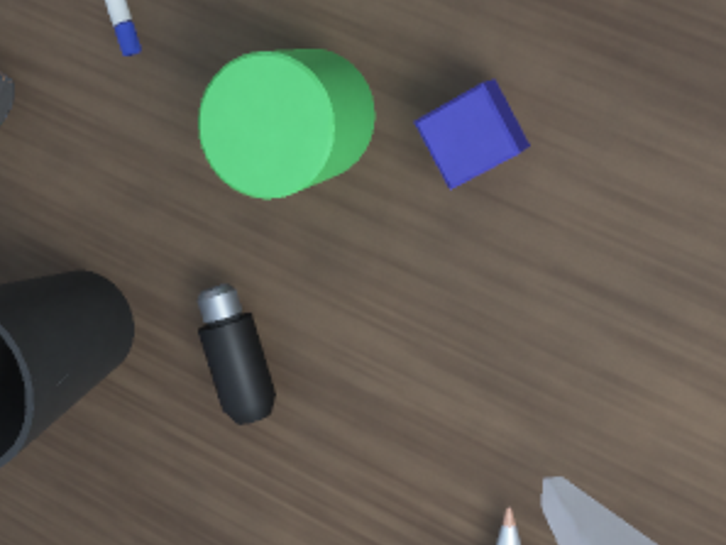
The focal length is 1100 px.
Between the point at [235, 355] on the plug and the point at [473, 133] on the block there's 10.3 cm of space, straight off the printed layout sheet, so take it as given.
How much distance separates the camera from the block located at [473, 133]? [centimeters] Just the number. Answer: 31.1
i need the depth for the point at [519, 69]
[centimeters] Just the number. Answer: 32.6
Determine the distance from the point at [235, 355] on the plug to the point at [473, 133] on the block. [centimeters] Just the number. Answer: 10.3
